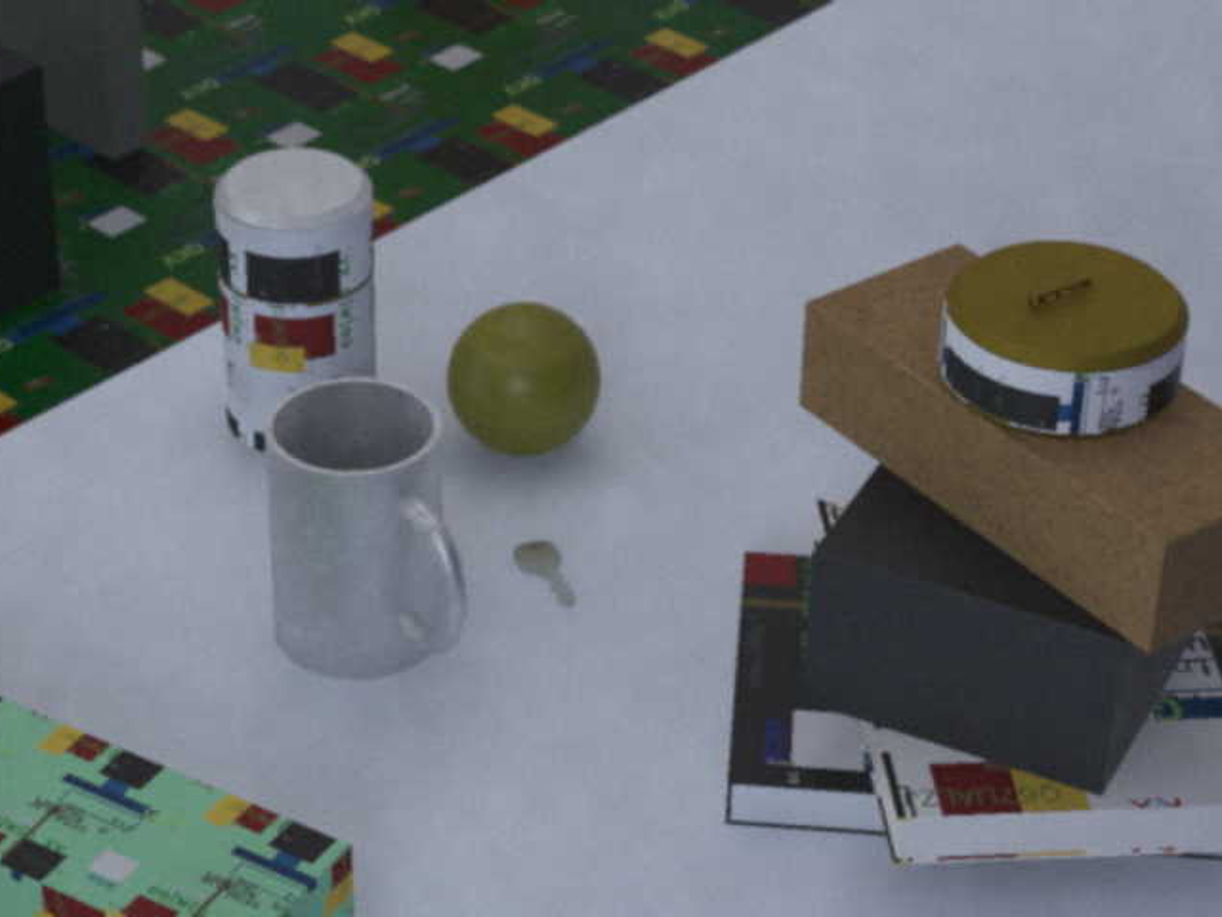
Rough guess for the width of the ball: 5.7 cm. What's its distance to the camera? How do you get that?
Real size ≈ 6.5 cm
Endpoints: (447, 379), (600, 379)
Size in pixels = 600 − 447 = 153 px
Focal length ≈ 3240 px
Distance from the camera = focal length × real size ÷ size in pixels = 3240 × 6.5 ÷ 153 = 137.6 cm
